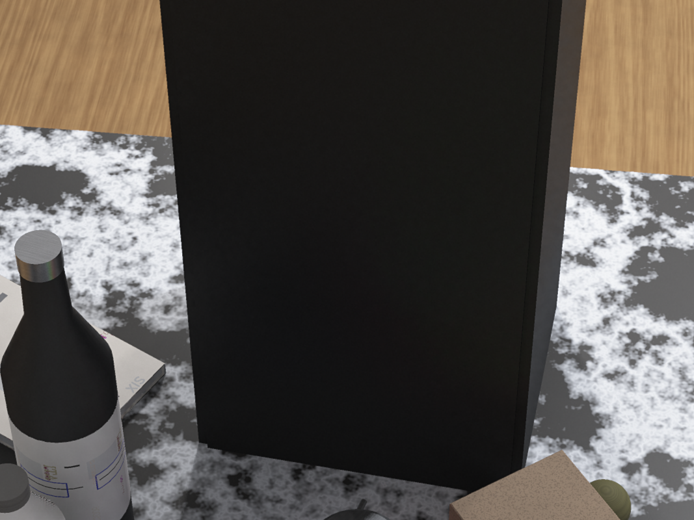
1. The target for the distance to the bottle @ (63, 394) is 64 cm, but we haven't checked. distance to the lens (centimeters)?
143
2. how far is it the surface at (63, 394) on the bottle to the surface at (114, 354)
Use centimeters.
26
